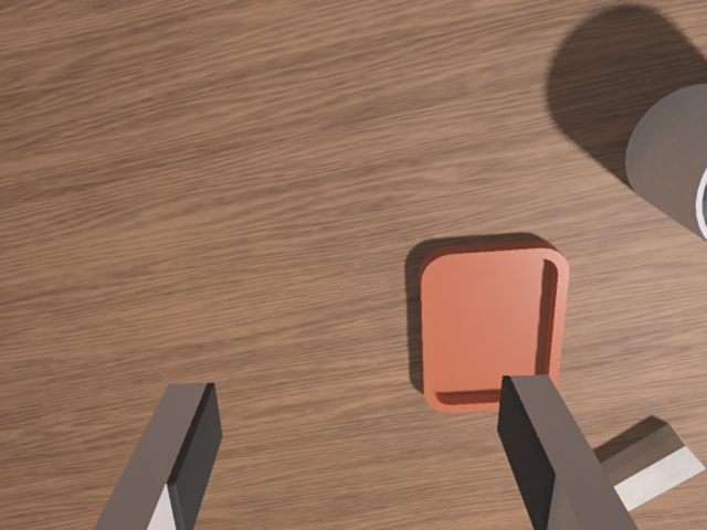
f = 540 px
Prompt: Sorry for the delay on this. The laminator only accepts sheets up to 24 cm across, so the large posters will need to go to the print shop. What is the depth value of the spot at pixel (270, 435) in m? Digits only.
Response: 0.464

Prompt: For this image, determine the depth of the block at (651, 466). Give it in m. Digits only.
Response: 0.441

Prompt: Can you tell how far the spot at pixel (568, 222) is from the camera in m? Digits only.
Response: 0.379

